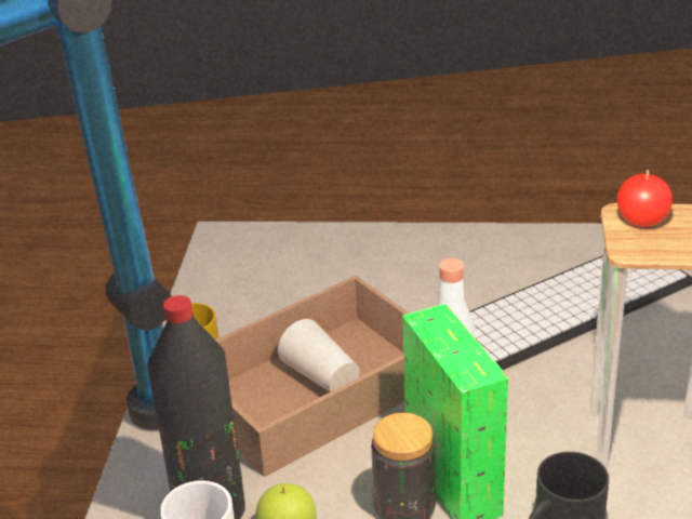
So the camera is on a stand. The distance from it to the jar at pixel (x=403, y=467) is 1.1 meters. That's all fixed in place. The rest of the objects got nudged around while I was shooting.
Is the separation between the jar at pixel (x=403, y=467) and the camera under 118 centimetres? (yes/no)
yes
